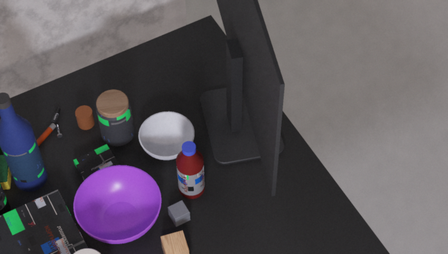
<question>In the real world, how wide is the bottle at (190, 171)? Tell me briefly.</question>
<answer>I'd estimate 6 centimetres.</answer>
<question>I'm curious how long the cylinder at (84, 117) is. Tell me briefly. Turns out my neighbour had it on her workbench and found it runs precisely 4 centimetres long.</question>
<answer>I'll go with the given 4 centimetres.</answer>
